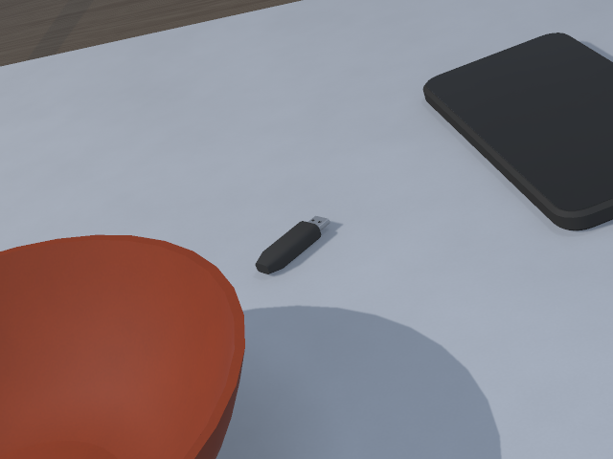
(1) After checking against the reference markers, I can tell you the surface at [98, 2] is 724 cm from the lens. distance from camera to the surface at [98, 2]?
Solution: Depth: 724 cm.
